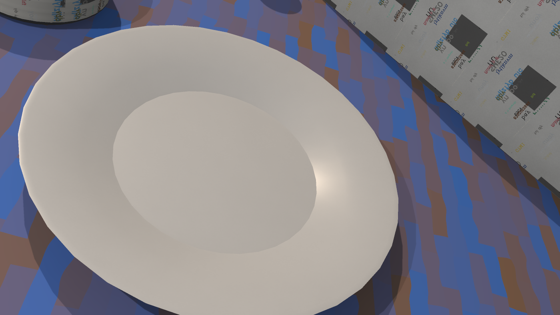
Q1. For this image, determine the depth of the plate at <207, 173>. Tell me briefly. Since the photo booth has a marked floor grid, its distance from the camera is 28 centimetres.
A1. 28 centimetres.

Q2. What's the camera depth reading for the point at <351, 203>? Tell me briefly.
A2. 29.1 centimetres.

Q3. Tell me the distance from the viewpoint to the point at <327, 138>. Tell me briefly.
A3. 32.1 centimetres.

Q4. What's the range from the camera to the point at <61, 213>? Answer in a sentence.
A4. The depth is 22.2 centimetres.

